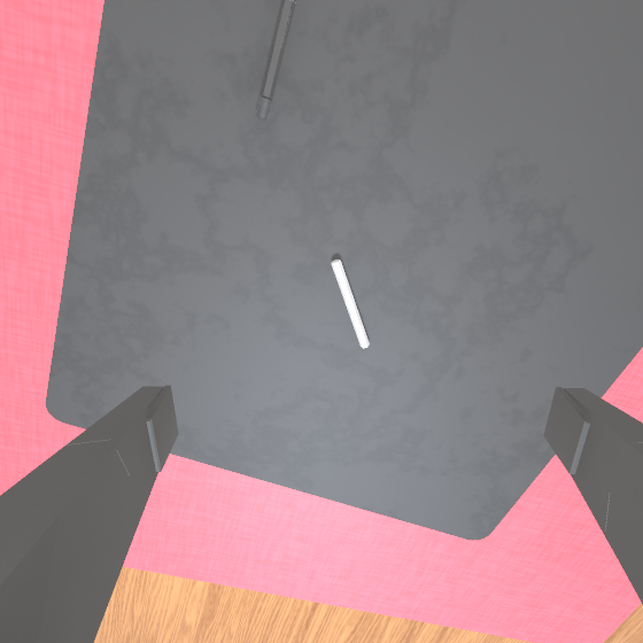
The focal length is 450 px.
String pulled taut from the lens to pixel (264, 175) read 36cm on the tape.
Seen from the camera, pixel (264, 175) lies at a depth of 36cm.
